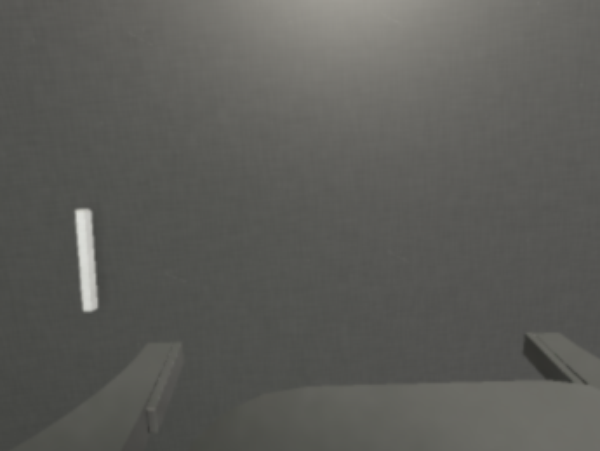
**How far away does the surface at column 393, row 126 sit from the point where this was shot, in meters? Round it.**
Approx. 0.3 m.

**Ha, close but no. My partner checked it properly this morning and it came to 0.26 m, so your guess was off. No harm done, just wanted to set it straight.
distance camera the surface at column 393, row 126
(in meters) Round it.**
0.26 m.

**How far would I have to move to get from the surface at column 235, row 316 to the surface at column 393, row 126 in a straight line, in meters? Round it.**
Approx. 0.15 m.

